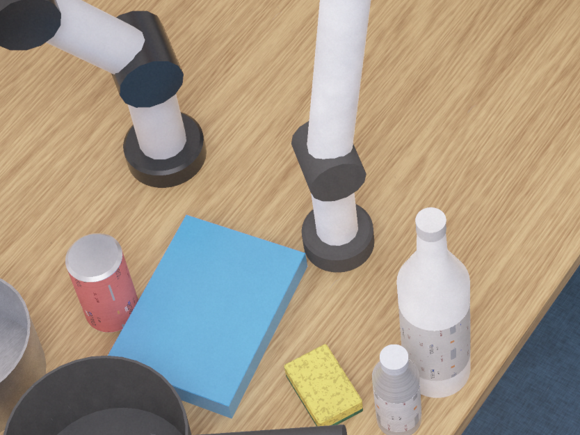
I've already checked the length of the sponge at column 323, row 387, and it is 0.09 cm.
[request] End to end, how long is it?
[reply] 0.09 cm can't be right. It looks like about 0.09 m.
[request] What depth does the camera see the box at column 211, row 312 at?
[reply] 1.83 m.
